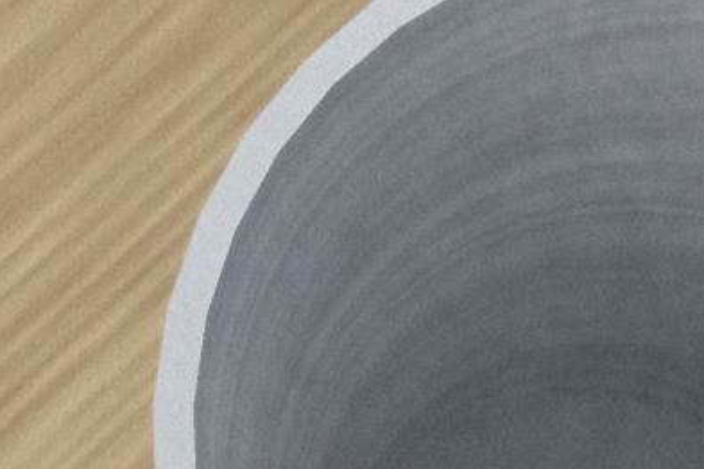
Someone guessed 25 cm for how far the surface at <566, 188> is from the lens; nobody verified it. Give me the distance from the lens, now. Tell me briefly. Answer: It's 22.1 cm away.
